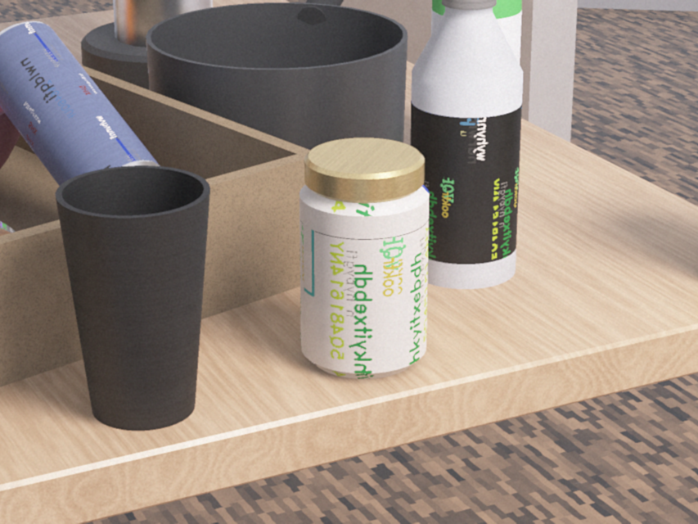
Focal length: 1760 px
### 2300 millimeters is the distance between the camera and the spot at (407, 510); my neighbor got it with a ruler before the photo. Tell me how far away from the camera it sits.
2300 millimeters.

